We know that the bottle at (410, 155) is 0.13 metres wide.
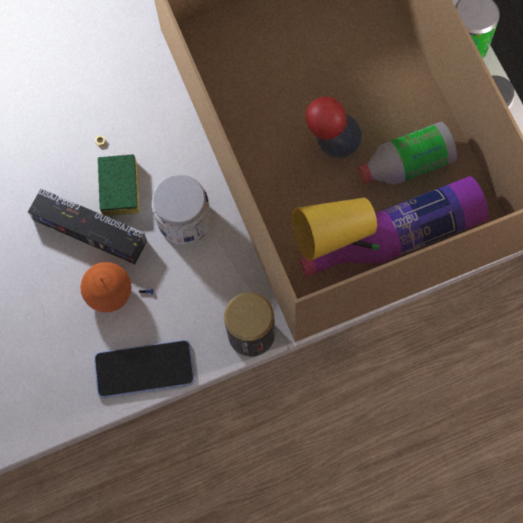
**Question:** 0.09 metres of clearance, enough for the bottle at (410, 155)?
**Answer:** Nope

